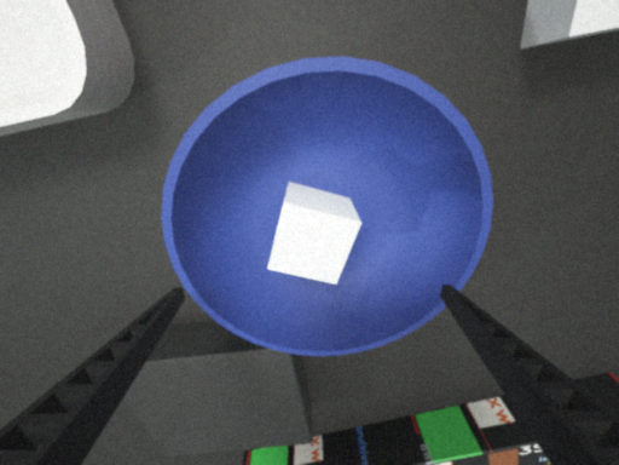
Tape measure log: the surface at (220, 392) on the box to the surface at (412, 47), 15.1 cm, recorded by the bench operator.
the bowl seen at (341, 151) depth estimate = 8.6 cm
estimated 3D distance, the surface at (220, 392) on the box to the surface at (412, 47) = 15.1 cm
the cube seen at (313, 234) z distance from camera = 7.4 cm
